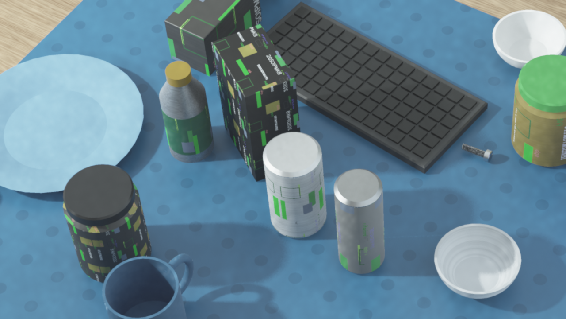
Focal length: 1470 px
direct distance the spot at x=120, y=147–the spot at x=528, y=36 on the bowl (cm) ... 54
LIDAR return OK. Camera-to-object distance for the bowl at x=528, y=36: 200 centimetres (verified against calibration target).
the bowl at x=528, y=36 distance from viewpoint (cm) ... 200
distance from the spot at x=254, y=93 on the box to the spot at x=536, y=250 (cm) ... 39
